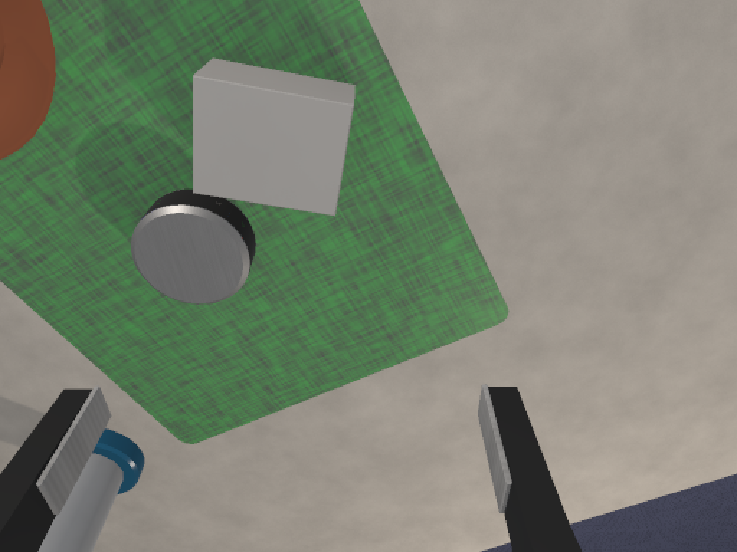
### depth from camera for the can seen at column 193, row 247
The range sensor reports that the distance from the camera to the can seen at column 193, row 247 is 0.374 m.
0.374 m

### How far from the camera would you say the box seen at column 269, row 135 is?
Approx. 0.316 m

